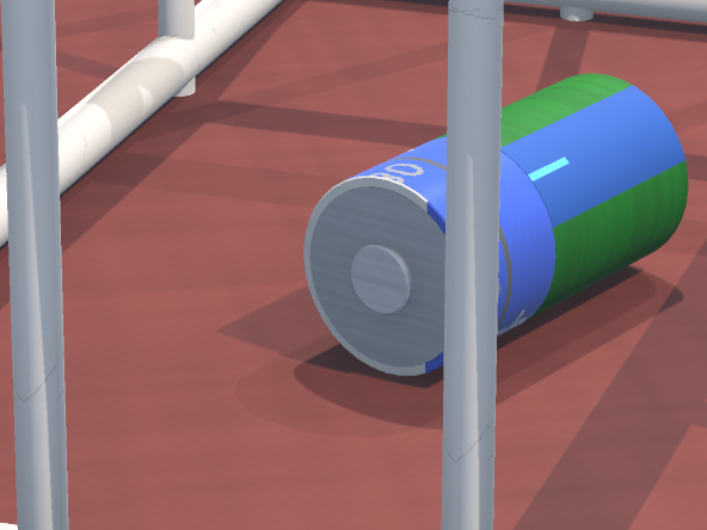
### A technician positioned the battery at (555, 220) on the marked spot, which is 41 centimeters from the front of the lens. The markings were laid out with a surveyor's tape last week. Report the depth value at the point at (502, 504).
37.9 centimeters.

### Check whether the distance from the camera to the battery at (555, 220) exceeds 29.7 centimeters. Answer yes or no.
Yes.

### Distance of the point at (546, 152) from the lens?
41.4 centimeters.

